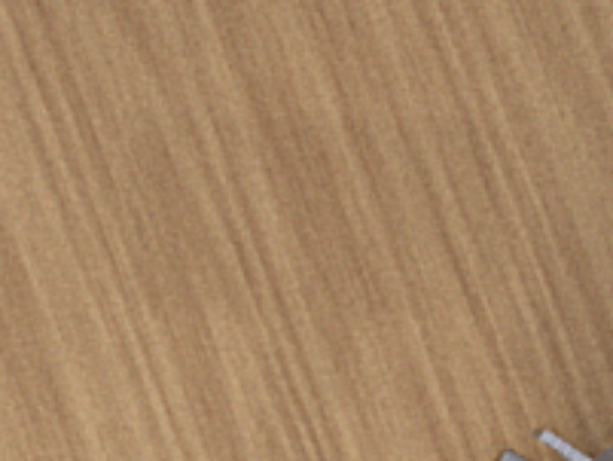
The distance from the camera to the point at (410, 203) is 7.3 in.
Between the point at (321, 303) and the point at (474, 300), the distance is 1.1 in.
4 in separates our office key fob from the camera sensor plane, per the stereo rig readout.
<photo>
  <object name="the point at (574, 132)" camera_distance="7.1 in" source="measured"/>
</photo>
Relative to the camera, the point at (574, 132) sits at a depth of 7.1 in.
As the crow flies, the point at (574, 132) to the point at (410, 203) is 1.2 in.
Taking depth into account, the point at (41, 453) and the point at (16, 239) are 1.5 in apart.
